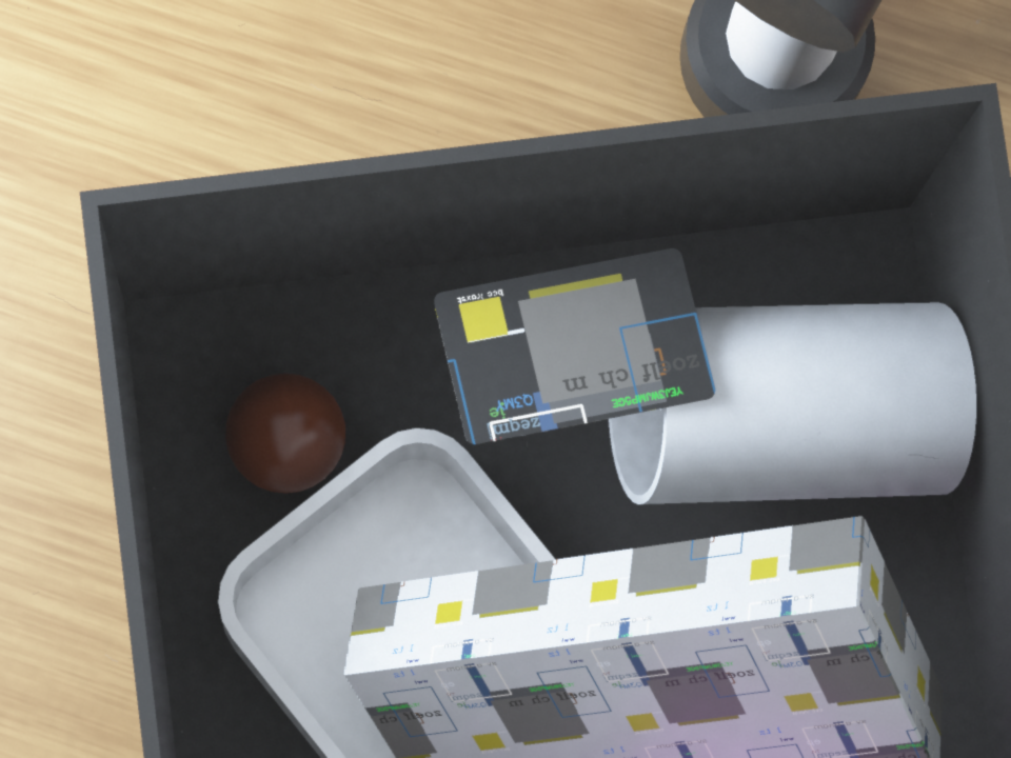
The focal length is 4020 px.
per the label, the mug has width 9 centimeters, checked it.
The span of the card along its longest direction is 12 centimeters.
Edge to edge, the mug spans 9 centimeters.
